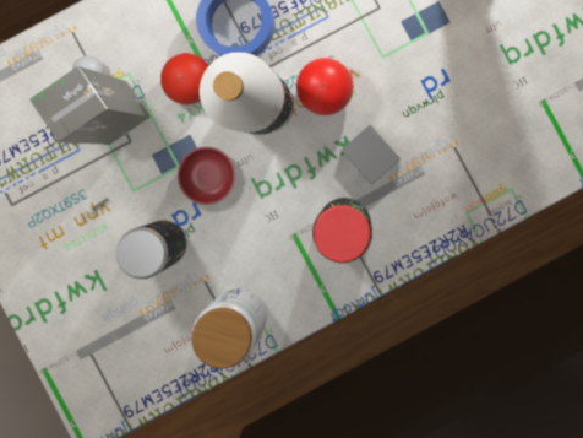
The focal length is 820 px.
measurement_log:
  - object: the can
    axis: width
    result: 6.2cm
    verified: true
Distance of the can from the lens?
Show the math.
True size = 6.2 cm (from the question)
Opposite edges: (140, 226), (161, 270)
Size in pixels = √((161 - 140)² + (270 - 226)²) = 49 px
Depth = focal length × true size / size in pixels = 820 × 6.2 / 49 = 103.8 cm
